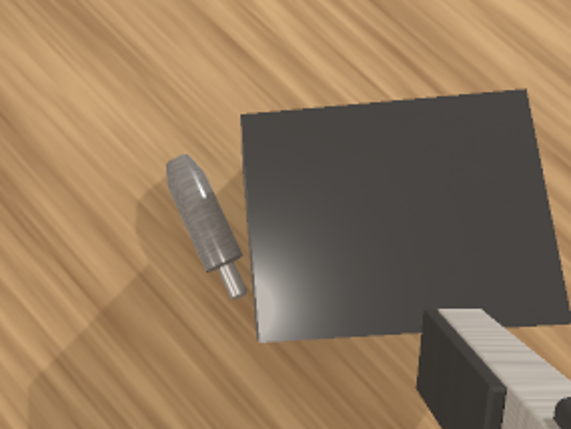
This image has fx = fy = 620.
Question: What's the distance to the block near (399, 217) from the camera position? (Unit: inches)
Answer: About 5.8 inches.

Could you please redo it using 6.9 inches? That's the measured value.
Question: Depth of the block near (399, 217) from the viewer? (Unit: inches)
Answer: No need to estimate: it's 6.9 inches.

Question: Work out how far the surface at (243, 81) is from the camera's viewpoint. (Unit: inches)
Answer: 9.6 inches from the camera.

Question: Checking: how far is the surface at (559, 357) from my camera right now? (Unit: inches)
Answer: It's 9.2 inches away.

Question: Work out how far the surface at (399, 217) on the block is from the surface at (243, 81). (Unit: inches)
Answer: Straight line: 3.9 inches.

